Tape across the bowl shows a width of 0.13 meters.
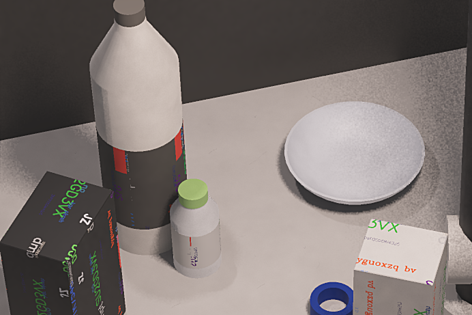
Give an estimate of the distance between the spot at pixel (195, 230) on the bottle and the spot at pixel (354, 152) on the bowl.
0.22 meters
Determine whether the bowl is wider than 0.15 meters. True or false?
False
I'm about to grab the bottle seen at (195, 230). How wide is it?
0.04 meters
